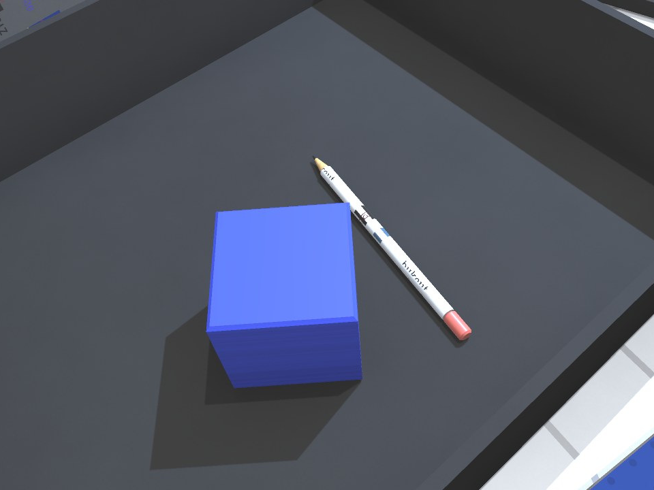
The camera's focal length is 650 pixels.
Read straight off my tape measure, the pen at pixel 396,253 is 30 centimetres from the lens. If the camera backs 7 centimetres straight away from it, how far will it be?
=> 37 centimetres
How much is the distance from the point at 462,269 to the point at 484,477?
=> 9.9 centimetres
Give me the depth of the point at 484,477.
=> 23.1 centimetres
